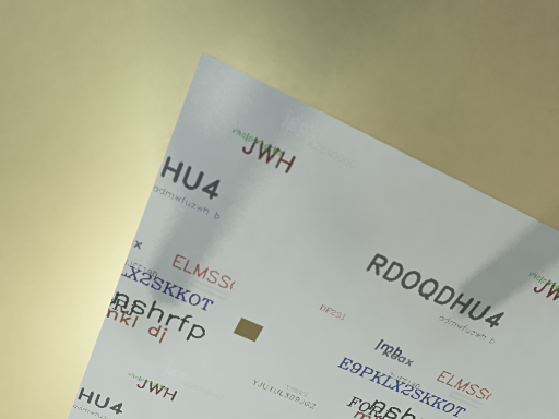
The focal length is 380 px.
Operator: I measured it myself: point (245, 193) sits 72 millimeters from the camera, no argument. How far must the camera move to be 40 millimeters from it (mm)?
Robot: 32
